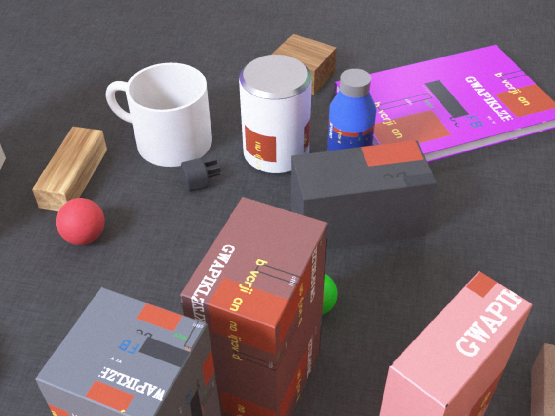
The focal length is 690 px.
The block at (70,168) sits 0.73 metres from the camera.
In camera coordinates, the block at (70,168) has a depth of 0.73 metres.
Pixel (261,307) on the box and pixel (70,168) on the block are 0.372 metres apart.
